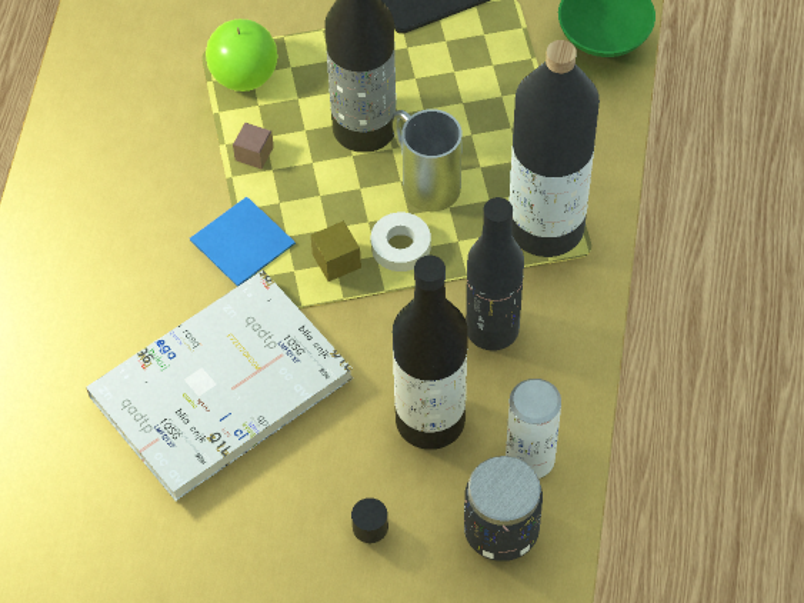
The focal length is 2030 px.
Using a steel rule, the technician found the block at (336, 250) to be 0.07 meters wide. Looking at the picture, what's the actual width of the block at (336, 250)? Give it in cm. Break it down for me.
Actual span ~ 7.0 cm, as given
Answer: 7.0 cm
